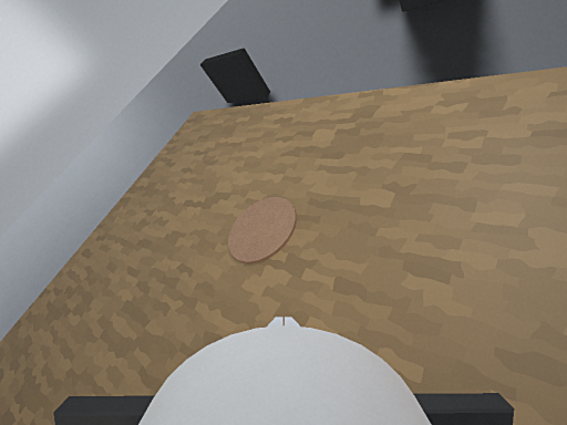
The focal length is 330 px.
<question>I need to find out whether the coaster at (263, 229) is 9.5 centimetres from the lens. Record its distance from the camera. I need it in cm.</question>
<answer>40.4 centimetres</answer>
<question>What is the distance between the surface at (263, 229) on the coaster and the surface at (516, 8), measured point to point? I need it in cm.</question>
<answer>216.9 centimetres</answer>
